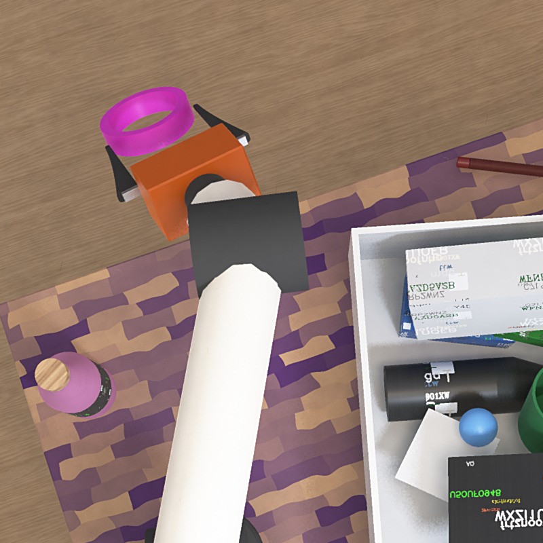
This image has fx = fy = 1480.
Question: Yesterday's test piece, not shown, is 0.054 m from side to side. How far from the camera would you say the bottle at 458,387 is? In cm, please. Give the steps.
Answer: True size: about 5.4 cm
Edge pixels: (463, 359), (466, 410)
Apparent size = sqrt((466 - 463)^2 + (410 - 359)^2) = 51 px
Distance from the camera = focal length * true size / apparent size = 1480 * 5.4 / 51 = 156.7 cm
